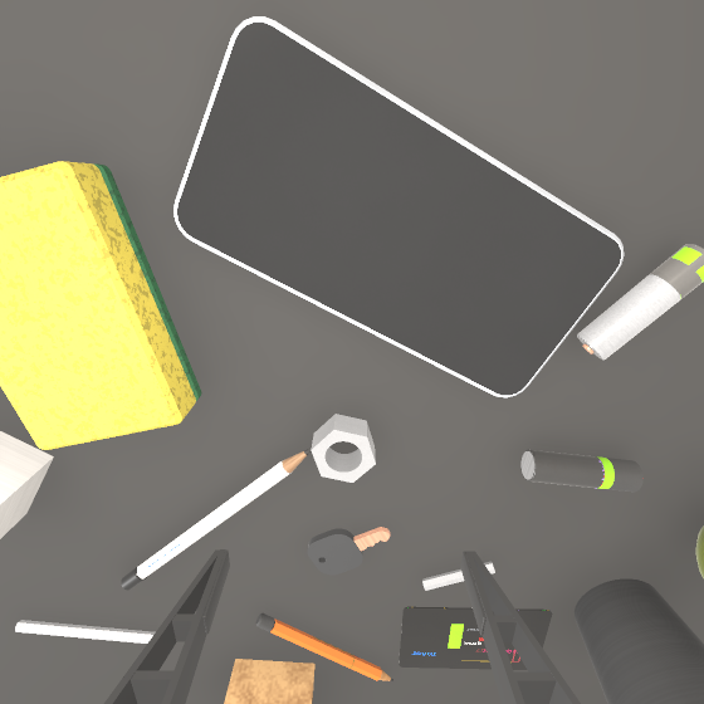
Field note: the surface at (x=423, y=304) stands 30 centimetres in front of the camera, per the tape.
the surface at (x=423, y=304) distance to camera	30 centimetres
